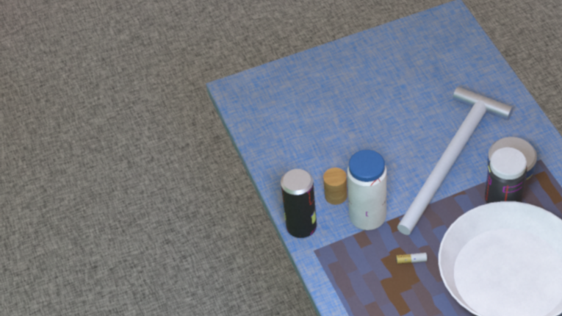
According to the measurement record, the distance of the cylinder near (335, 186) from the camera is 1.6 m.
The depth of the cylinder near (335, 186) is 1.6 m.
